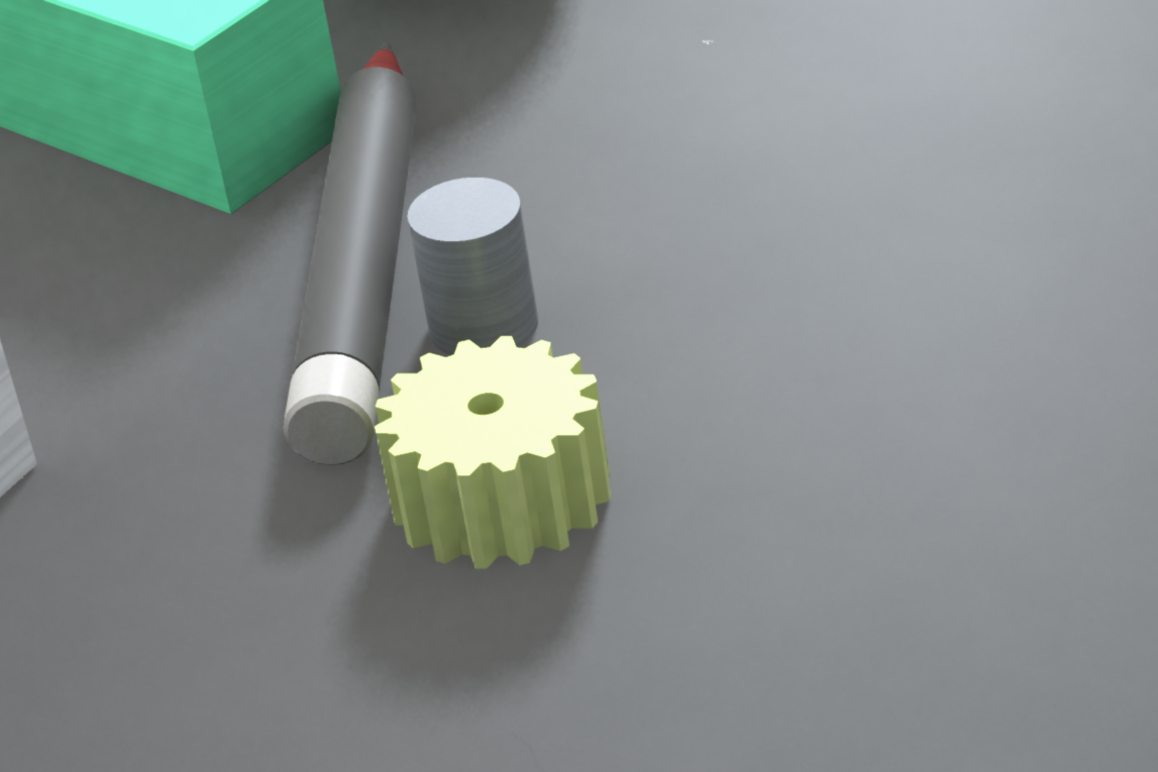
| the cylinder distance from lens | 58.2 cm. |
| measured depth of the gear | 53.4 cm. |
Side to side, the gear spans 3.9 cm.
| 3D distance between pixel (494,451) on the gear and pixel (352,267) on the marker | 7.4 cm. |
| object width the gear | 3.9 cm. |
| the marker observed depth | 56.1 cm. |
